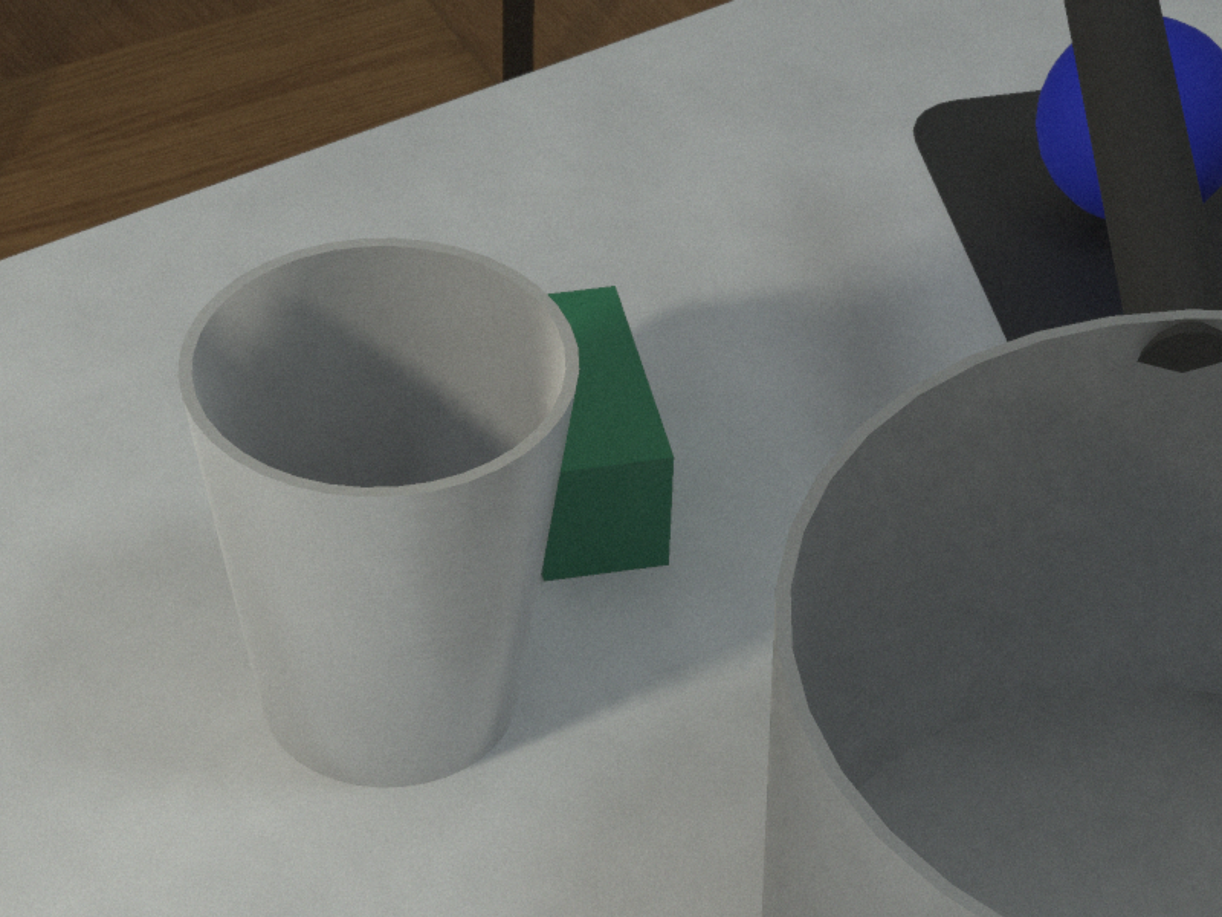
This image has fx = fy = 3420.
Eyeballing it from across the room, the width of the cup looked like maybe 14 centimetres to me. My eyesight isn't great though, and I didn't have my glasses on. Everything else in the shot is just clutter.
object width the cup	8 centimetres
